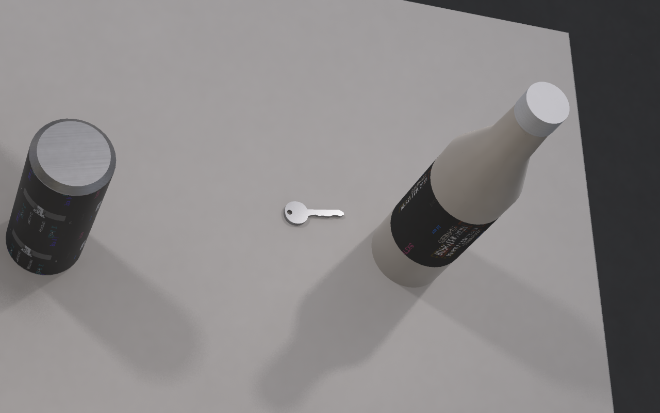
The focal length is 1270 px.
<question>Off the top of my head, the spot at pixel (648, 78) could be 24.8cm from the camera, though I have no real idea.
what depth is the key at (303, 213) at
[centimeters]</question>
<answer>Roughly 96.7cm.</answer>
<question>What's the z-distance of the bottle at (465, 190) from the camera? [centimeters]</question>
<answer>The camera is 85.1cm from the bottle at (465, 190).</answer>
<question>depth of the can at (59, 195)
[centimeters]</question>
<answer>Maybe 77.2cm.</answer>
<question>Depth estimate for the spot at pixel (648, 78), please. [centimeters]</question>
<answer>214.1cm, roughly.</answer>
